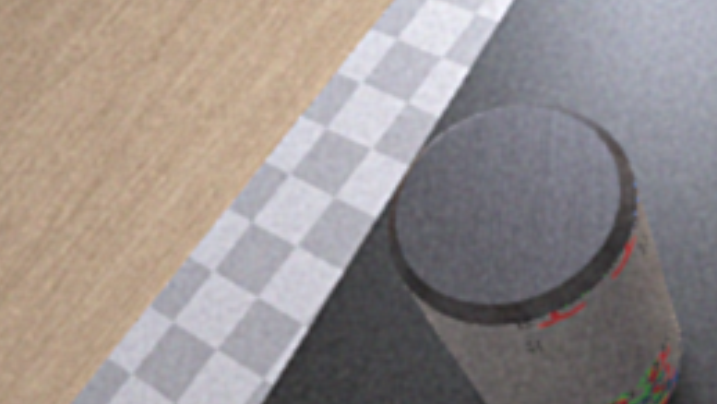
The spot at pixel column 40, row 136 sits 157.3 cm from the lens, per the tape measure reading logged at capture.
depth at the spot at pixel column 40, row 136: 157.3 cm
